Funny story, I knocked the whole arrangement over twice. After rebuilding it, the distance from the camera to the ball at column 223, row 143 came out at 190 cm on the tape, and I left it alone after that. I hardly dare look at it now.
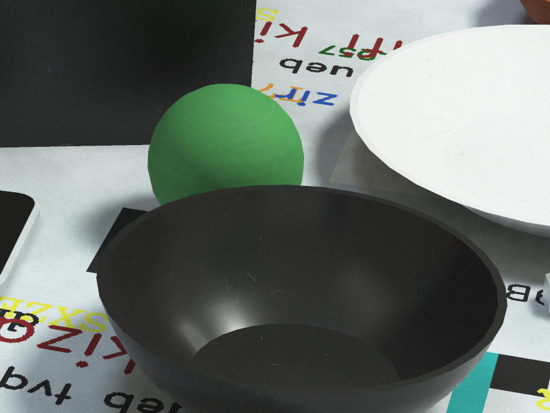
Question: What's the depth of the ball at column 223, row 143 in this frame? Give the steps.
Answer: Depth = 190.0 cm (from the question)
Answer: 190.0 cm
